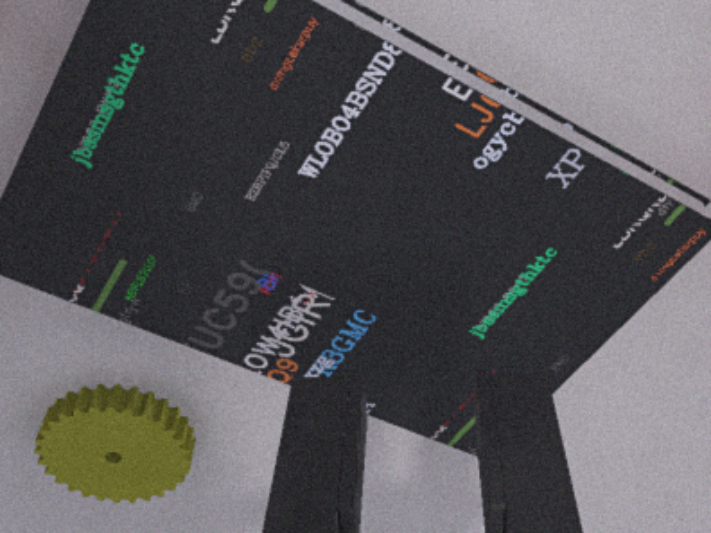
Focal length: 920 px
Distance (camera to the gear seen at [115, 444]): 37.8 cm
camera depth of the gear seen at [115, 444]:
37.8 cm
